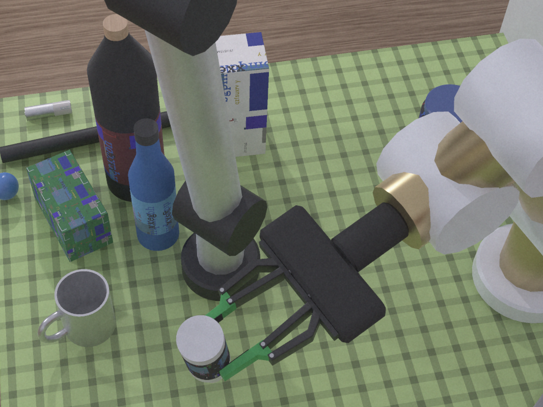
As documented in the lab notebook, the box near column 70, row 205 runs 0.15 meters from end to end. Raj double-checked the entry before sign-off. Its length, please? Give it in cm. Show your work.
Physical size = 15.0 cm (from the question)
No estimate is needed, so the answer is 15.0 cm.
